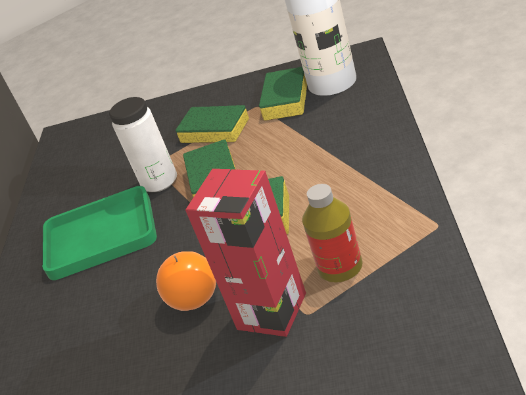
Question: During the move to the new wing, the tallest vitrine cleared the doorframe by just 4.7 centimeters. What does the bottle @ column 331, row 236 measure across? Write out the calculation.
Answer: Distance ≈ 92.6 cm
Endpoints: (308, 239), (353, 226)
Size in the image = √((353 − 308)² + (239 − 226)²) = 47 px
Focal length ≈ 750 px
Real size = distance × size in the image / focal length = 92.6 × 47 / 750 = 5.8 cm
